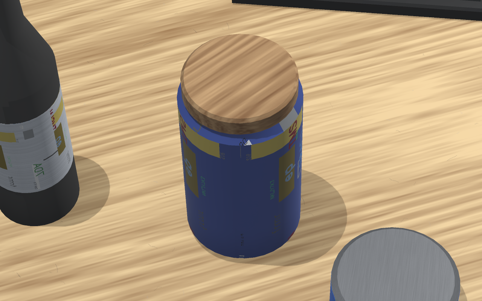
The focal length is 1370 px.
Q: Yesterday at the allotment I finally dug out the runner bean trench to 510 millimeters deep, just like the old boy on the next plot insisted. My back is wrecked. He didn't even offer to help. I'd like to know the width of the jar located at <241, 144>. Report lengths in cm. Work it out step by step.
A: Depth ≈ 88.7 cm
Opposite edges: (181, 146), (301, 146)
Apparent span = 301 - 181 = 120 px
Physical span = depth * apparent span / focal length = 88.7 * 120 / 1370 = 7.8 cm
